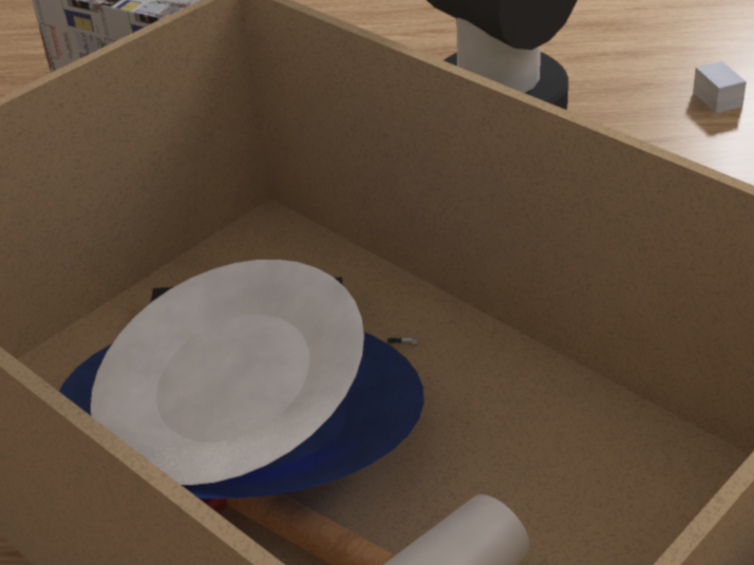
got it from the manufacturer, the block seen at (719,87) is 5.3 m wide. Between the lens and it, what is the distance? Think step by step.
5.3 m can't be right, so I'll go by the picture.
True size: about 5.3 cm
Endpoints: (694, 93), (744, 80)
Apparent size = sqrt((744 - 694)^2 + (93 - 80)^2) = 52 px
Focal length: about 1240 px
Depth = focal length * true size / apparent size = 1240 * 5.3 / 52 = 126.4 cm
